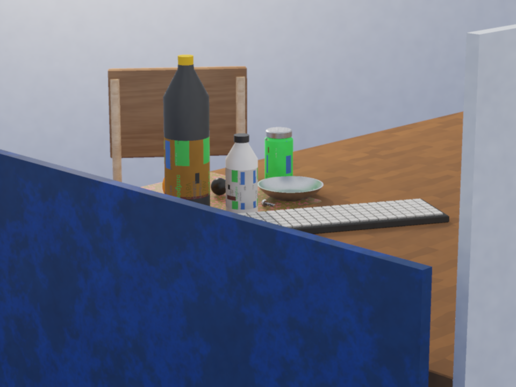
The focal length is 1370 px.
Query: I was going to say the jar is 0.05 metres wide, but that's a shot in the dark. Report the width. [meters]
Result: About 0.06 metres
